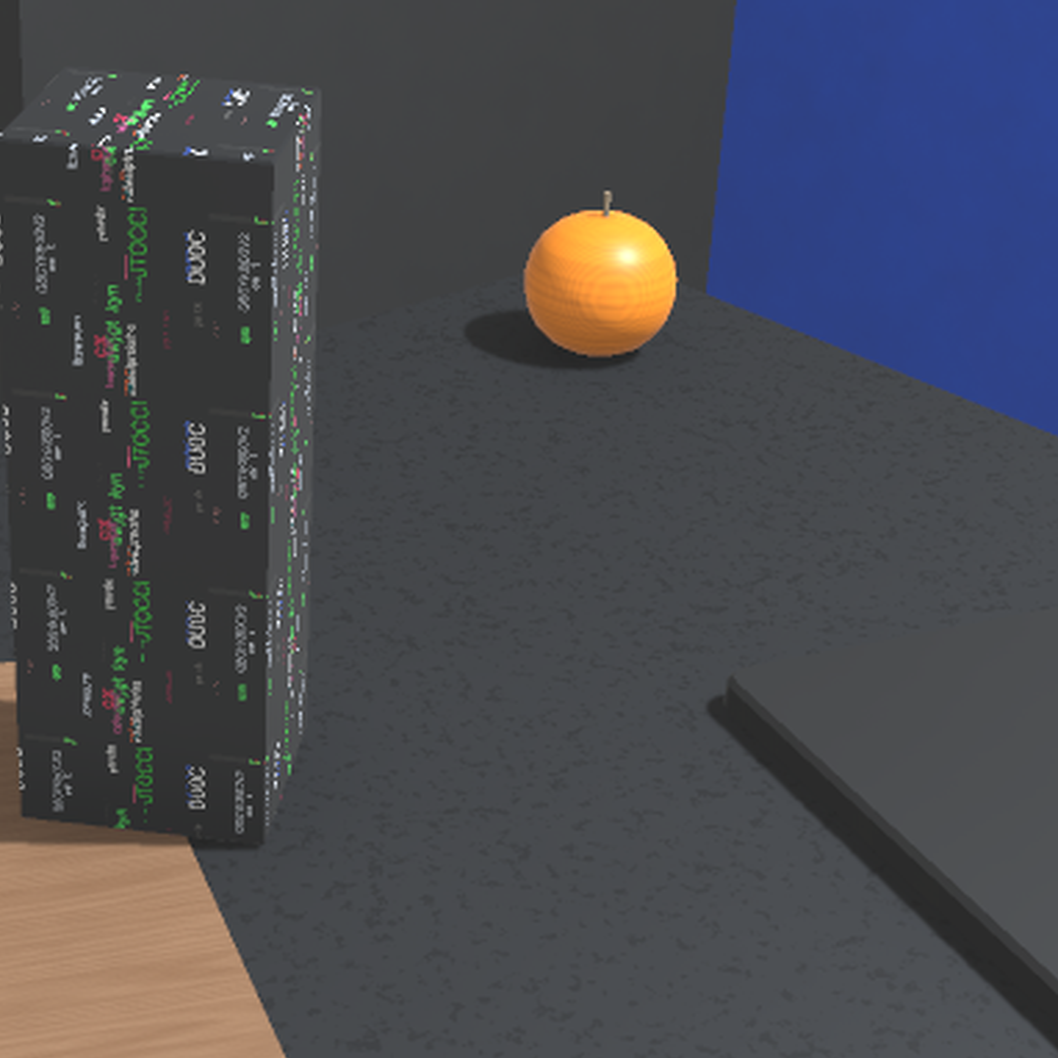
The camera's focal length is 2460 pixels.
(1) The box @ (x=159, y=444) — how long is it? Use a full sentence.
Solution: The true length of the box @ (x=159, y=444), not its pixel size, is 207 mm.
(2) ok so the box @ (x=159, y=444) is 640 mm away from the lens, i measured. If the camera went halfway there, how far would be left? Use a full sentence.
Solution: It works out to 320 mm.
